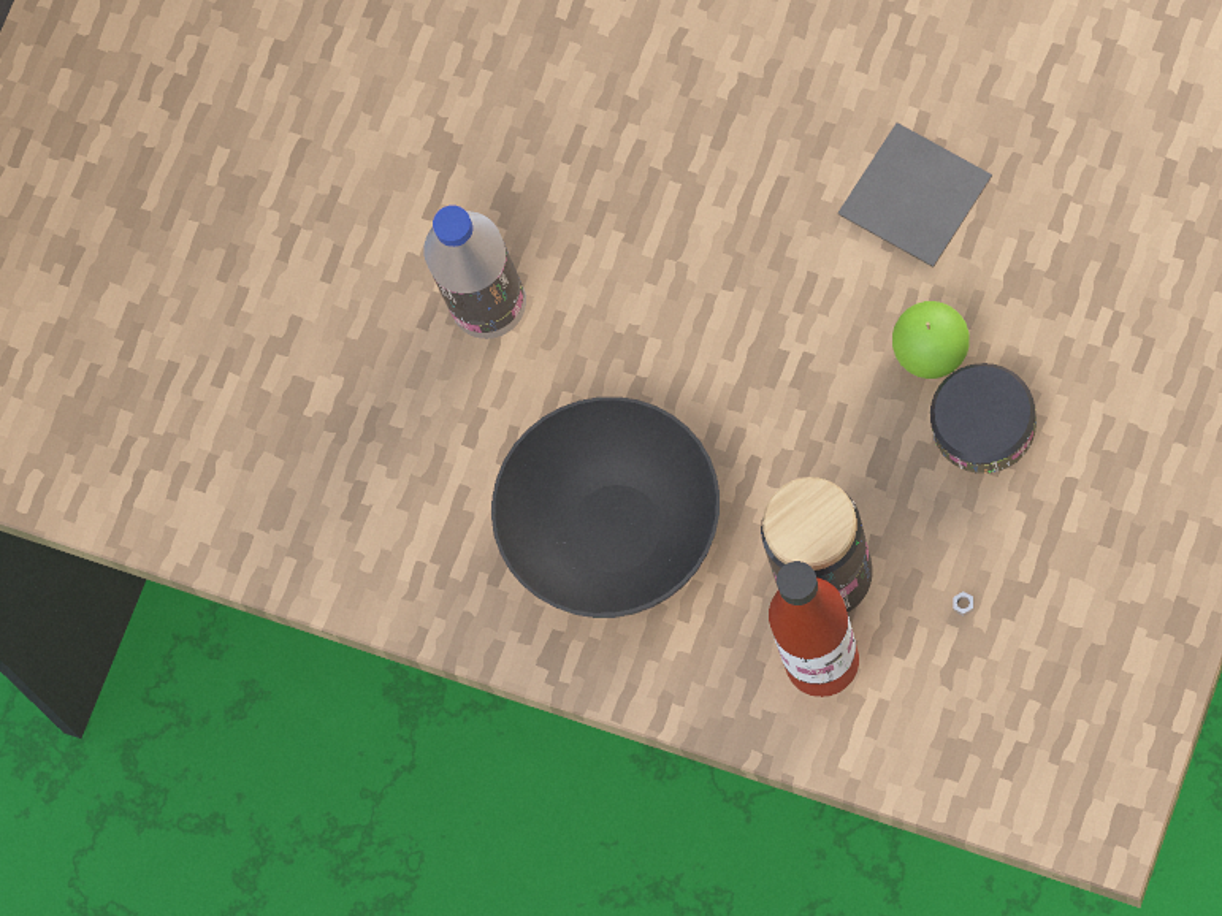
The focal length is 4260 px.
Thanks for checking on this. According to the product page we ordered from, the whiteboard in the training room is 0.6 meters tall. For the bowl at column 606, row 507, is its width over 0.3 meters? No
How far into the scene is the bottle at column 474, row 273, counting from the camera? 3.4 meters
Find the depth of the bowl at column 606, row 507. 3.5 meters
